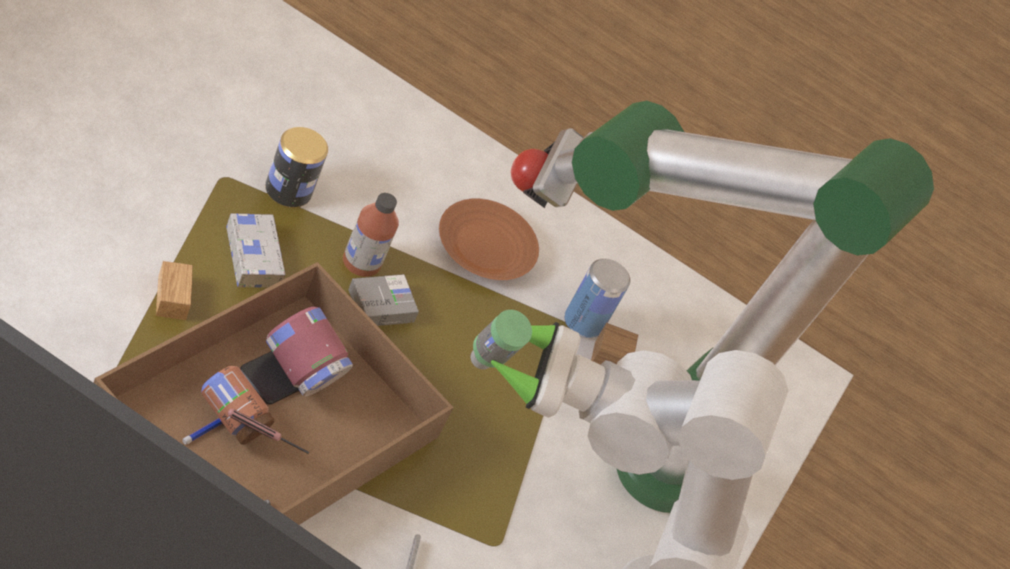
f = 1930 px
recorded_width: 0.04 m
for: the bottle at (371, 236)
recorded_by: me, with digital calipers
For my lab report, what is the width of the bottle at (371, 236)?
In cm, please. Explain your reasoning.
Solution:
Actual size ≈ 4.0 cm (your figure)
There's nothing to calculate: the width is 4.0 cm.
